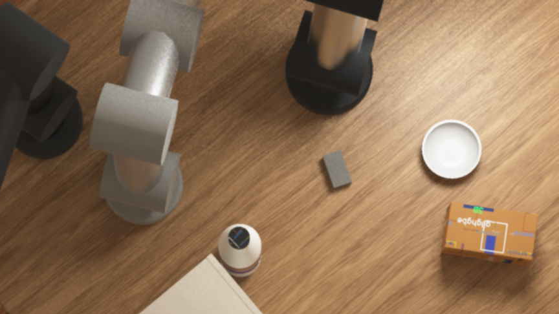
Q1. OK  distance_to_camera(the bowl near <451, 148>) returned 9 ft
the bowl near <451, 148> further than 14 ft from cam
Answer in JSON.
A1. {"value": false}

